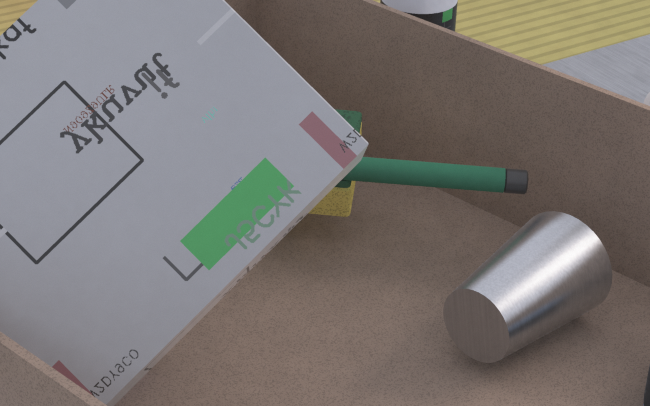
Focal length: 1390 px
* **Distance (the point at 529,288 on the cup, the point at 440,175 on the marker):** 11 cm.
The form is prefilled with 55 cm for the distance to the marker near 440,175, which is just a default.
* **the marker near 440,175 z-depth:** 84 cm.
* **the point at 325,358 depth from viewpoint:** 80 cm.
